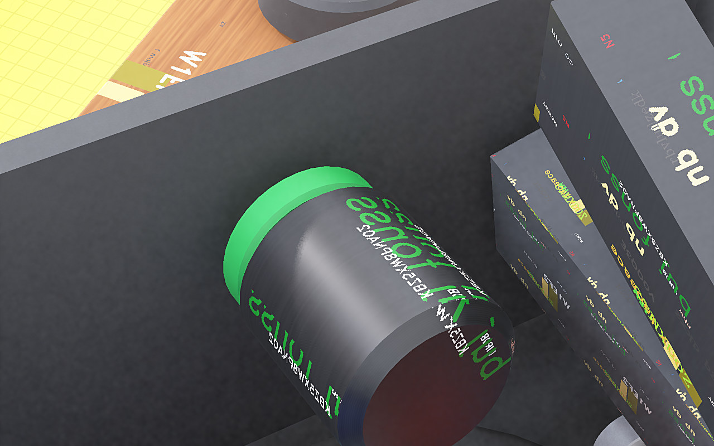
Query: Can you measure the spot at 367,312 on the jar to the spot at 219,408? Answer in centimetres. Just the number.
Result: 18.5
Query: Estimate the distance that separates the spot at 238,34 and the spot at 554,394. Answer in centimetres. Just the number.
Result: 29.9
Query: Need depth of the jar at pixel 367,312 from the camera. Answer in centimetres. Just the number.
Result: 50.6
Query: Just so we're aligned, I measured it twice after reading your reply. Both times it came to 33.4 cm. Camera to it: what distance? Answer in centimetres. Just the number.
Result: 33.4
